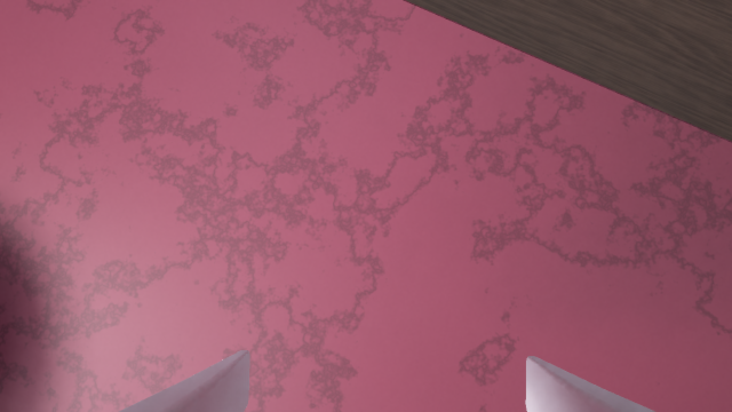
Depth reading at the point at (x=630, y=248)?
0.217 m.

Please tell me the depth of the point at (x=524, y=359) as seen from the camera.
0.212 m.

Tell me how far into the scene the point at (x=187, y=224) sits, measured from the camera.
0.227 m.

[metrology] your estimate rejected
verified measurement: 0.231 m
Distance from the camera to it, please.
0.231 m.

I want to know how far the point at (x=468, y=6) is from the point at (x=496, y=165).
0.822 m.

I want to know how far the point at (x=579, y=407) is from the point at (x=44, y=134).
0.29 m.

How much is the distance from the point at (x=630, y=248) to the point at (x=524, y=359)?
0.082 m.

